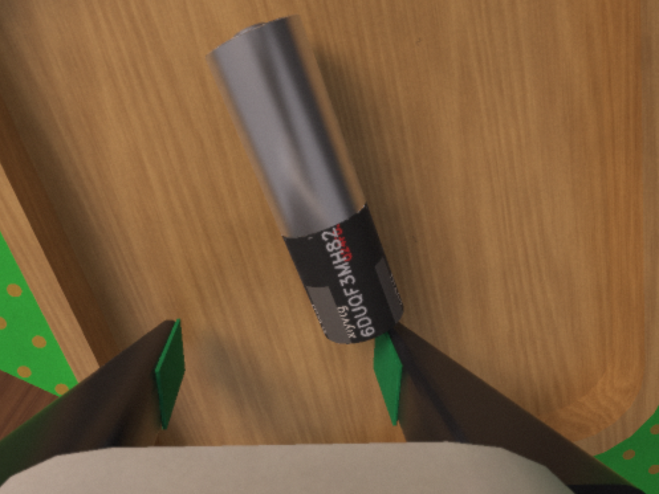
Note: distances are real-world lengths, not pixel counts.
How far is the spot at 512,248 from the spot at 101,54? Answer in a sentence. I get 4.4 in.
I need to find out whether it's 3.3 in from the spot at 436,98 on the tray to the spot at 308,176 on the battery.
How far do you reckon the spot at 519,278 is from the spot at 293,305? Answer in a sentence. I'd say 2.4 in.
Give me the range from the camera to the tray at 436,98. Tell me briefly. Depth: 4.4 in.
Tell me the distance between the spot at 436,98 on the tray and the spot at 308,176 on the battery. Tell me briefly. Approximately 1.6 in.
